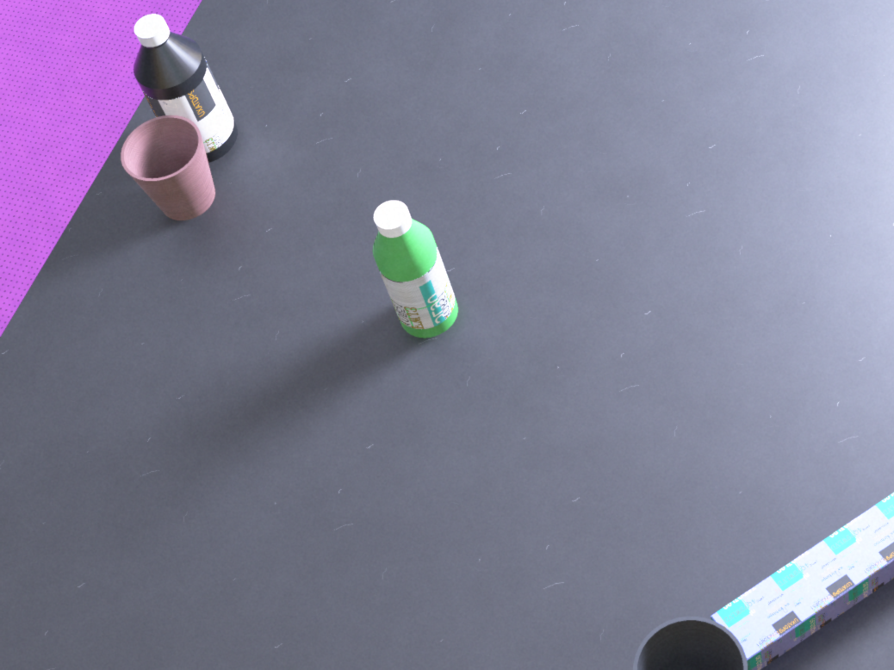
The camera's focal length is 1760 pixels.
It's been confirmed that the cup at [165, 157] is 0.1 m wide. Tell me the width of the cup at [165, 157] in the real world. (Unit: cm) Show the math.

Actual size ~ 10.0 cm (your figure)
So the width is 10.0 cm.
